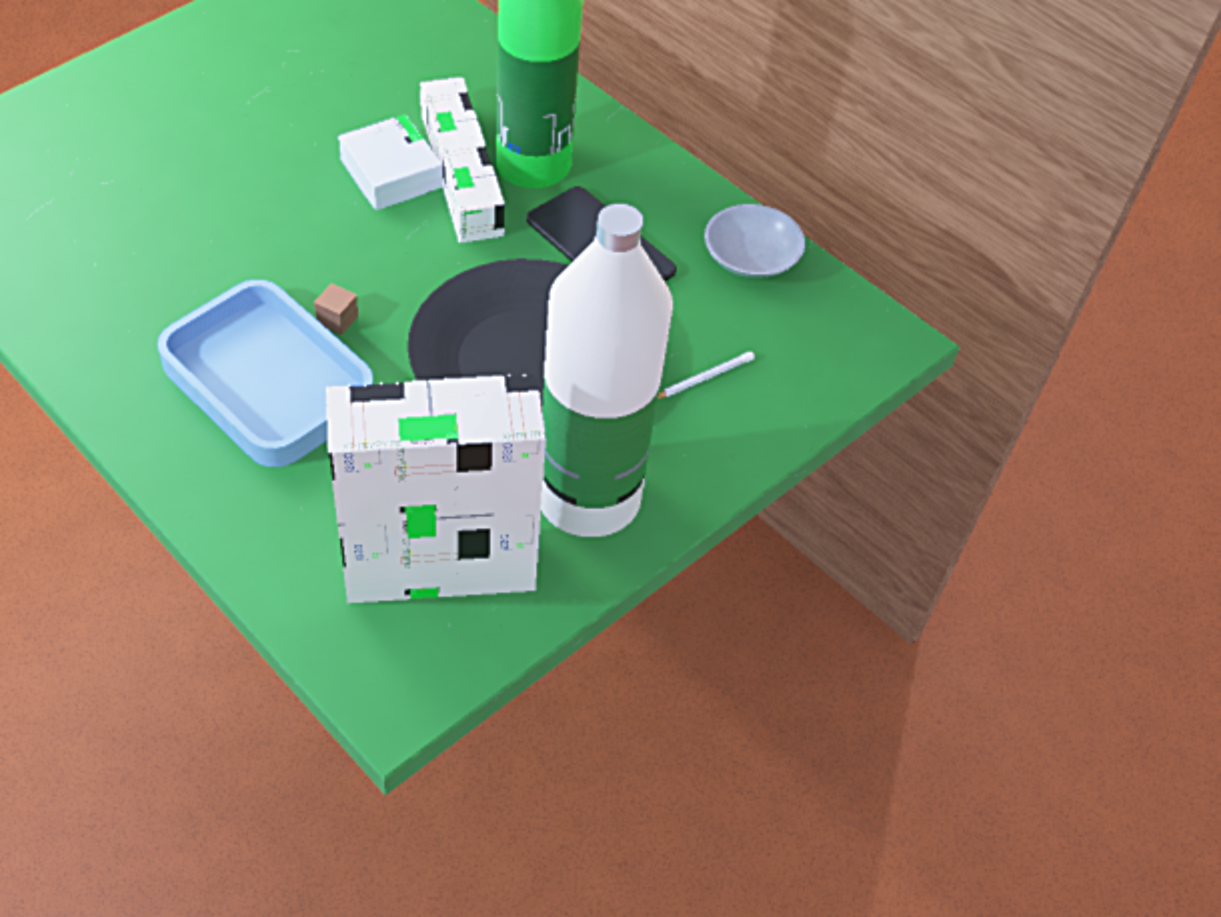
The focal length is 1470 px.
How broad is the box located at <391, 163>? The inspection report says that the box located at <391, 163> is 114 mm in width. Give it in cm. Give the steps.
Real span = 11.4 cm (from the question)
Answer: 11.4 cm
